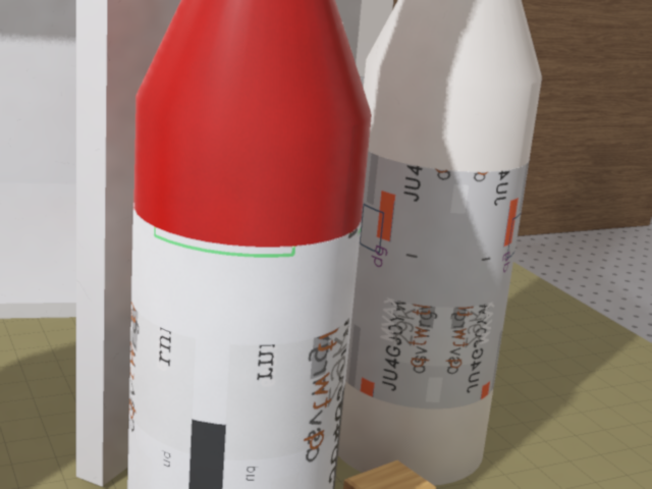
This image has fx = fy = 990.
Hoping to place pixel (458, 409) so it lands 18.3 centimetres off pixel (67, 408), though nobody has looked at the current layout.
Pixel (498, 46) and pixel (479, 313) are 11.5 centimetres apart.
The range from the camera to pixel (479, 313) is 43.1 centimetres.
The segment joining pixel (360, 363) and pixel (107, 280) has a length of 12.1 centimetres.
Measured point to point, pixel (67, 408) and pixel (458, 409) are 19.6 centimetres apart.
